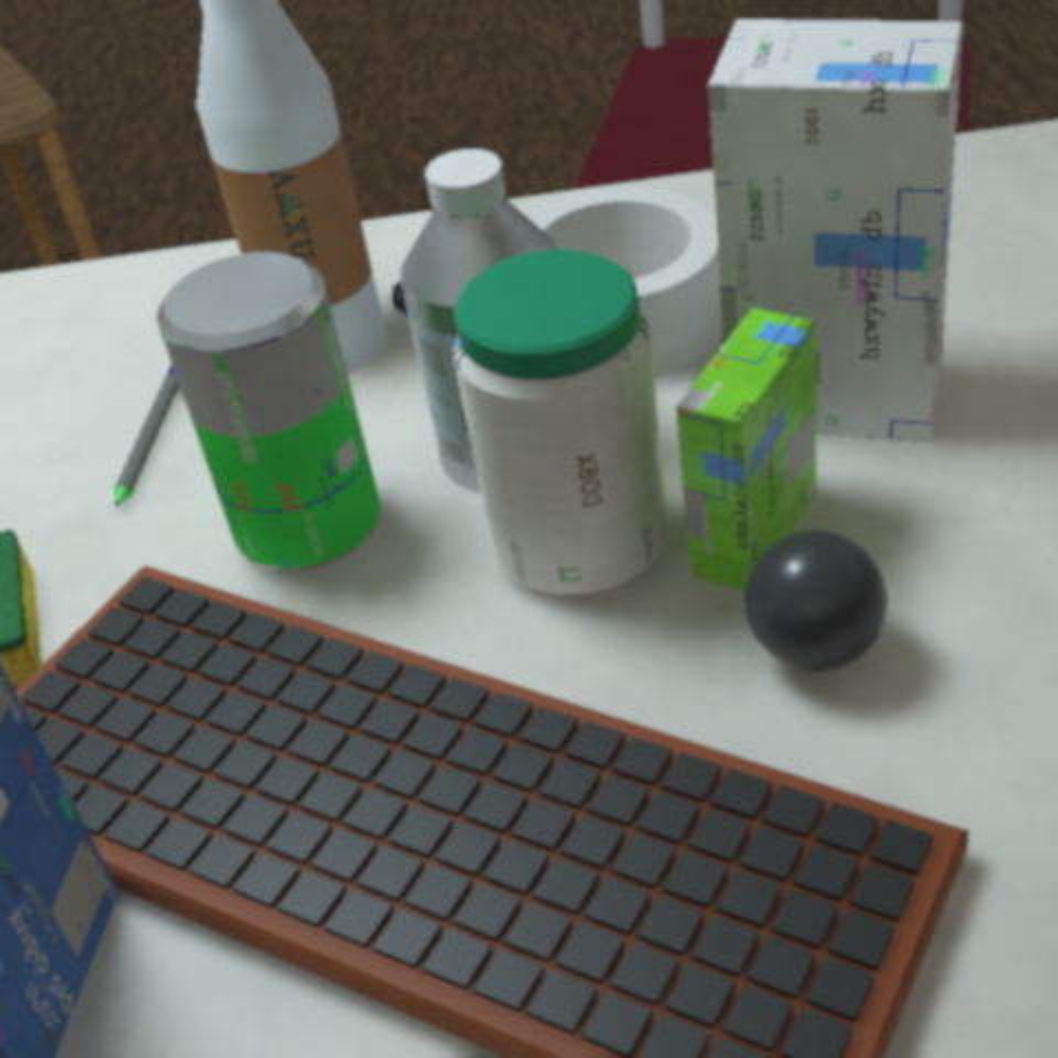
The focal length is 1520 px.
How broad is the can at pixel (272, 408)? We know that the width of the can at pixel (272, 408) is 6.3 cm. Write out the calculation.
Physical size = 6.3 cm (your figure)
Answer: 6.3 cm
